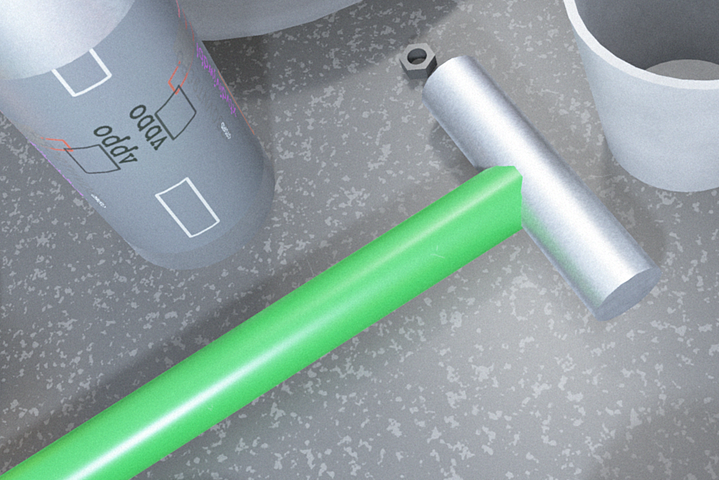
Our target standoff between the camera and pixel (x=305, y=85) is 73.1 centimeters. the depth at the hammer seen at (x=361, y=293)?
33.2 centimeters

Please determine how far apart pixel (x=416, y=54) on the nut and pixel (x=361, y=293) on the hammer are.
11.8 centimeters

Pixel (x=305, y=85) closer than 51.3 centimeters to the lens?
yes

